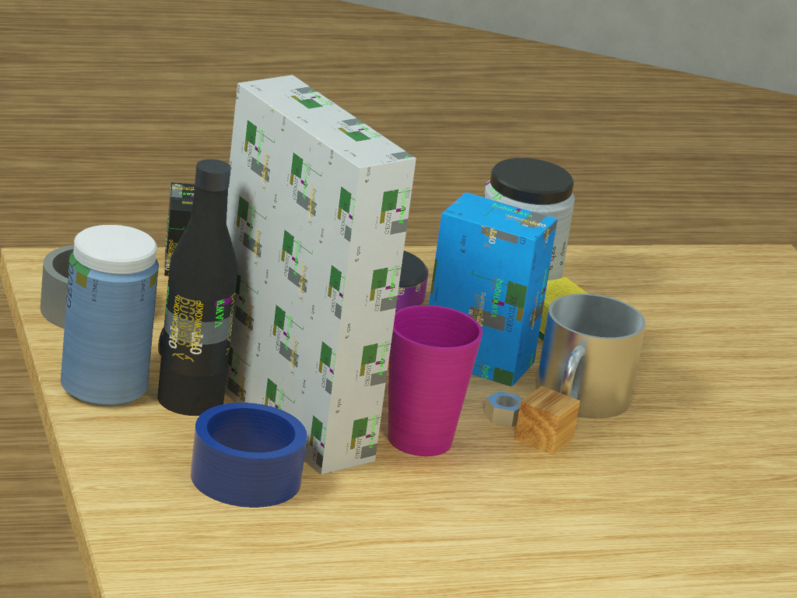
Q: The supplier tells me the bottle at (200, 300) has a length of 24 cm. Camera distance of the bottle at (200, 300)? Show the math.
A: Actual span = 24.0 cm, as given
Edges: (188, 415), (214, 159)
Span in pixels = sqrt((214 - 188)**2 + (415 - 159)**2) = 257 px
Focal length ~ 2690 px
Depth = focal length * actual span / span in pixels = 2690 * 24.0 / 257 = 251.2 cm
